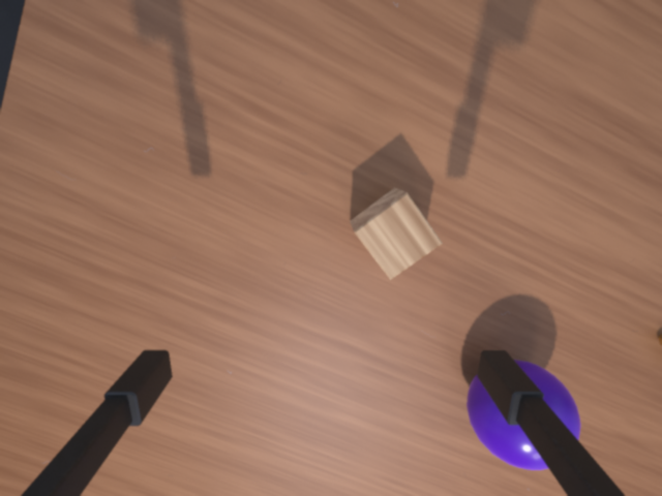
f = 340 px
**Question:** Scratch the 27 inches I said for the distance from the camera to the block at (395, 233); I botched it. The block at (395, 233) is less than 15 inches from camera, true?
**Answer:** yes

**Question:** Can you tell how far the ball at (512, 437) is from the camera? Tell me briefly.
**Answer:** Looks like 6 inches.

